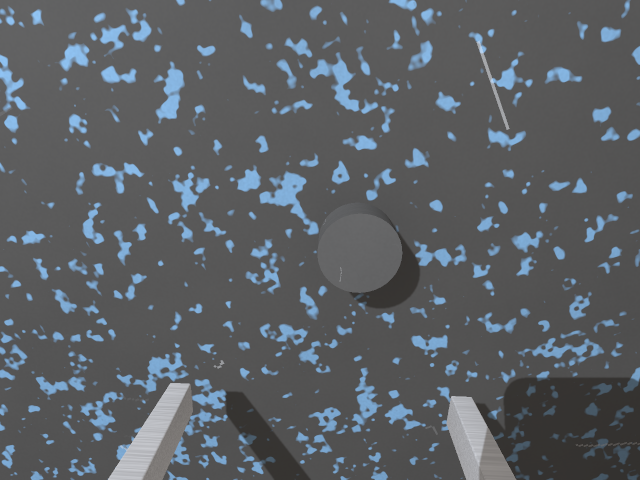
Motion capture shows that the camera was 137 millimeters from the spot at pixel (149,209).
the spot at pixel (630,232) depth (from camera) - 135 millimeters
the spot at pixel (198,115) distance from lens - 127 millimeters
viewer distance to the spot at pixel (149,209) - 137 millimeters
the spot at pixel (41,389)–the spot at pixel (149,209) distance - 93 millimeters
